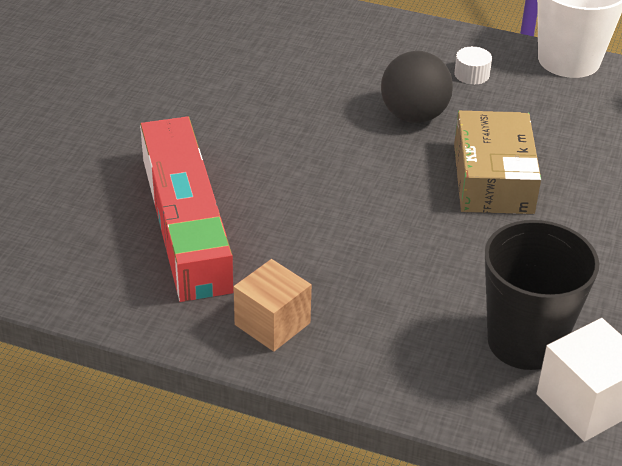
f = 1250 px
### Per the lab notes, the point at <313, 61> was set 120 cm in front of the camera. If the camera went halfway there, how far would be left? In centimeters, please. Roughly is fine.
60 cm

